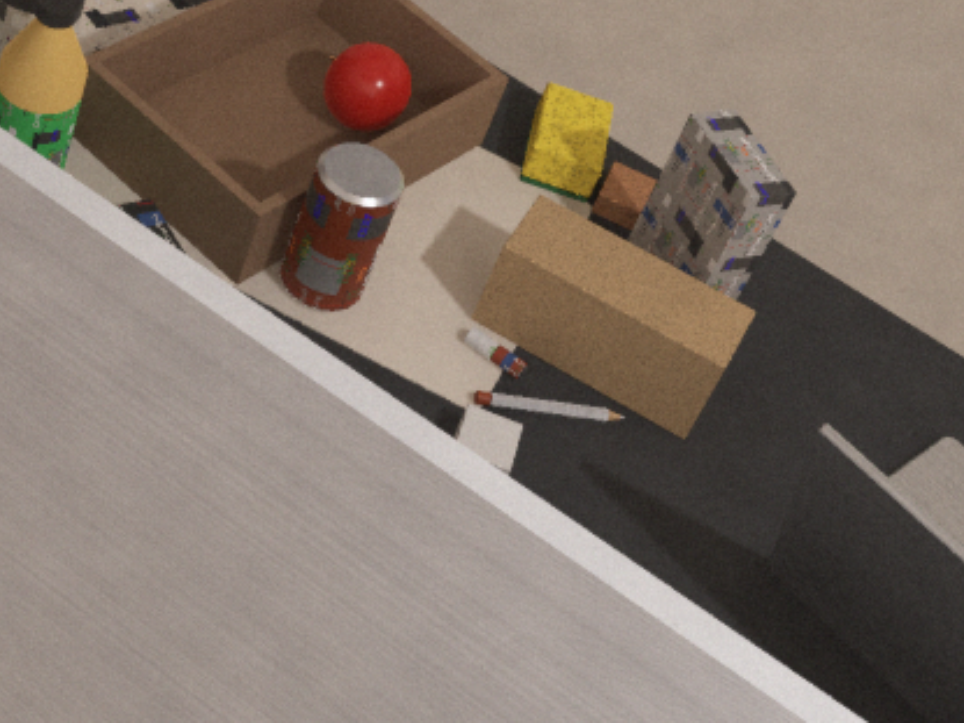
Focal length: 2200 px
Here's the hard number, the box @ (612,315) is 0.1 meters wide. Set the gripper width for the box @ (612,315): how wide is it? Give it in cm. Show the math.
Physical size = 10.0 cm, as given
There's nothing to calculate: the width is 10.0 cm.
